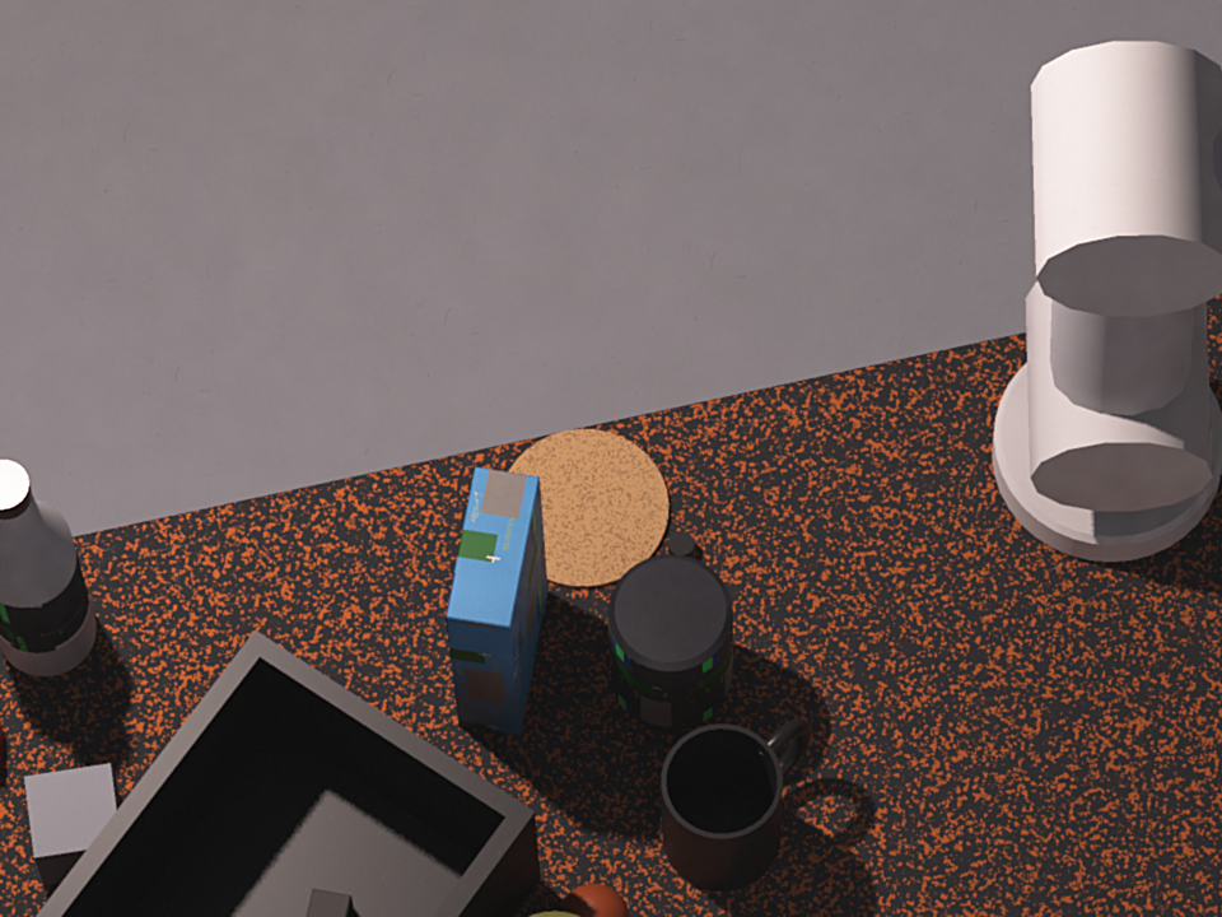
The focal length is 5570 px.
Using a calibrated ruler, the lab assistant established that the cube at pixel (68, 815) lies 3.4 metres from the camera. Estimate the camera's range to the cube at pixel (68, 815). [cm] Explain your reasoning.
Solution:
Distance = 340.0 cm (as stated)
Answer: 340.0 cm
